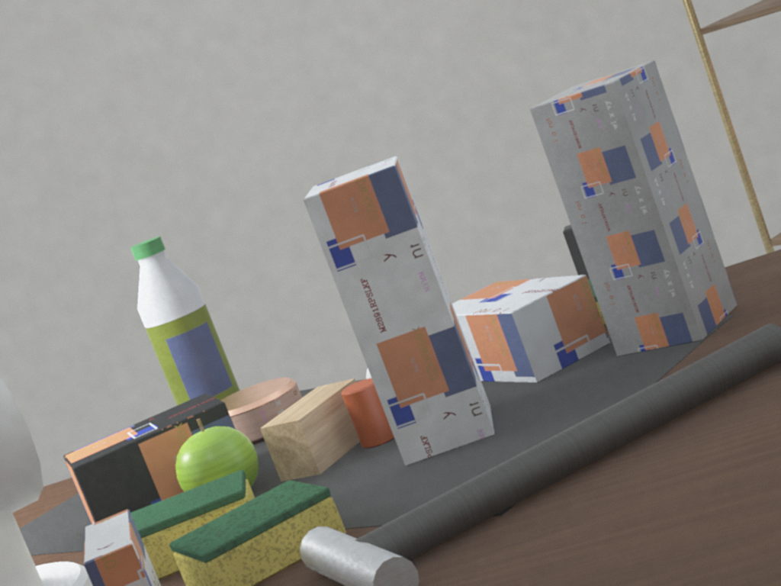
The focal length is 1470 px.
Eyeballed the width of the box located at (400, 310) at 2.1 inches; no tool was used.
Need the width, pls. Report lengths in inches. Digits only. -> 2.8
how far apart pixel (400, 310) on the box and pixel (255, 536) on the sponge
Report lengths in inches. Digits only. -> 7.8
